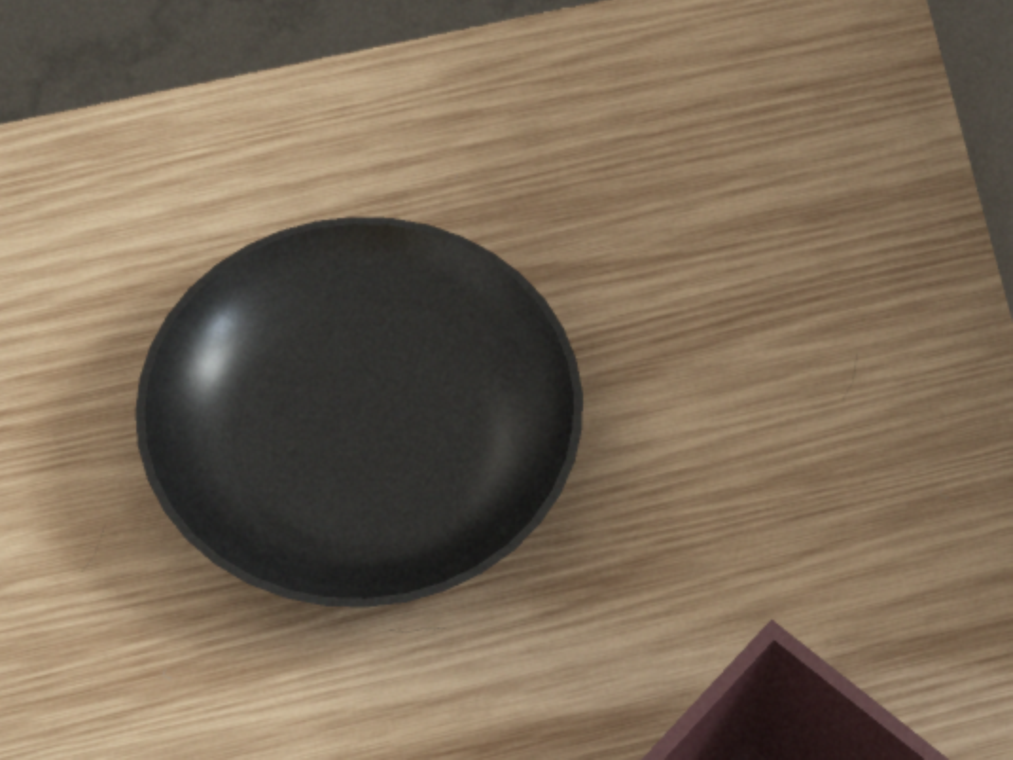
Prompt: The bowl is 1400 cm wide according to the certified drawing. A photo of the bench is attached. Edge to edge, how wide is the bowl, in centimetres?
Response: That 1400 cm doesn't fit this picture. I'd estimate 14.3 cm.

